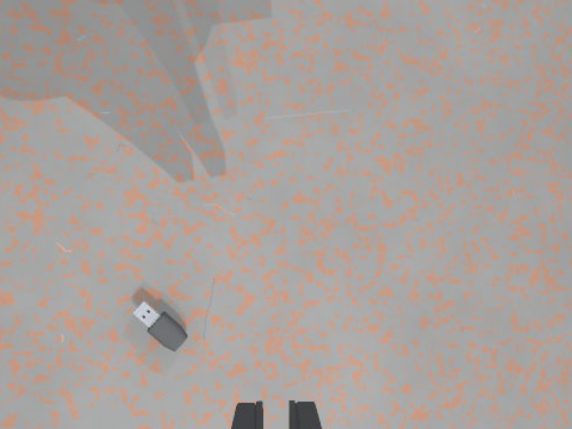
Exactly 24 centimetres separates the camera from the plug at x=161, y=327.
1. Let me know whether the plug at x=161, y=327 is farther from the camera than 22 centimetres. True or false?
True
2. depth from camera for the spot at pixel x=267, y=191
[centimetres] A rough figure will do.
Around 28 centimetres
